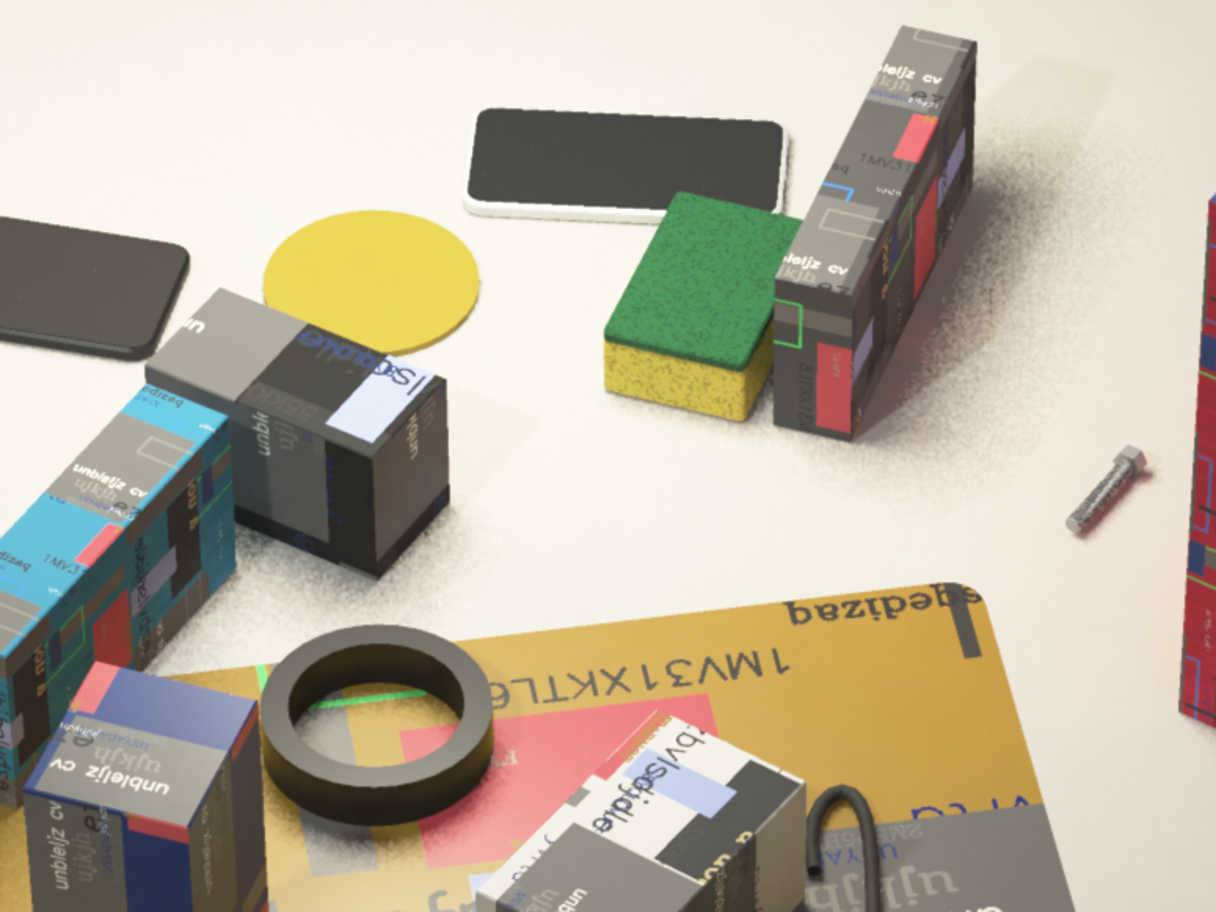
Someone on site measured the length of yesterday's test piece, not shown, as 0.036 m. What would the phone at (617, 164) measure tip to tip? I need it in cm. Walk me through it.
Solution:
Distance from the camera ≈ 374.2 cm
Opposite edges: (466, 160), (784, 175)
Size in pixels = √((784 − 466)² + (175 − 160)²) = 318 px
Focal length ≈ 8030 px
Physical size = distance from the camera × size in pixels / focal length = 374.2 × 318 / 8030 = 14.8 cm
